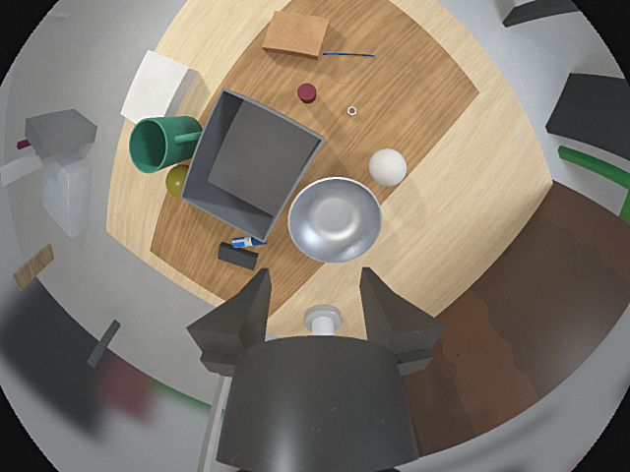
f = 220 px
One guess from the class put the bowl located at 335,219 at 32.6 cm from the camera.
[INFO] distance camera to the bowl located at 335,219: 36.6 cm
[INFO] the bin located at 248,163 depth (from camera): 32 cm
